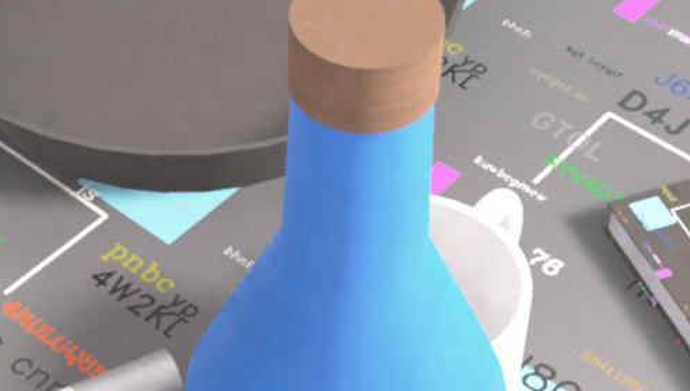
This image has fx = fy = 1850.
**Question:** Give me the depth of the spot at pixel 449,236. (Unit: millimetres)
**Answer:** Looks like 636 mm.

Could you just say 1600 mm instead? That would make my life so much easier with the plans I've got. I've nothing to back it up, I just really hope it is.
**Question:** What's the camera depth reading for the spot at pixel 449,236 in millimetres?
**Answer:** The spot at pixel 449,236 sits about 636 mm away.

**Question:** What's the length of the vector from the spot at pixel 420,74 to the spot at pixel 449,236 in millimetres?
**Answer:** Just about 289 mm.

